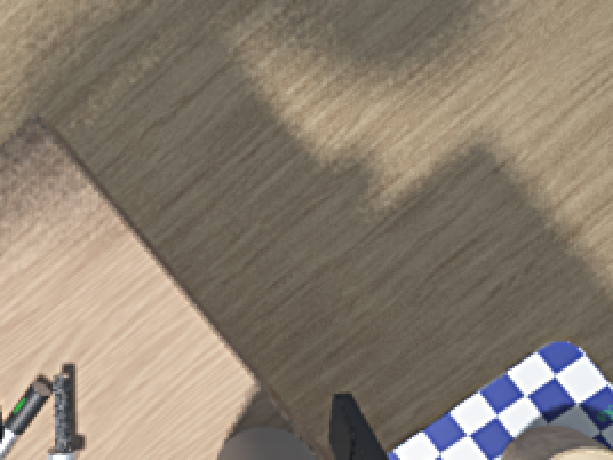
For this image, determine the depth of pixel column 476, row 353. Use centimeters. 94.2 cm
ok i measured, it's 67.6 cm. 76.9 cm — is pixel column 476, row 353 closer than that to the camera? yes
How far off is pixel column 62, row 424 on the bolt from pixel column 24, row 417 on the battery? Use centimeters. 1.8 cm
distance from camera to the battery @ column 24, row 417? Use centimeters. 18.6 cm
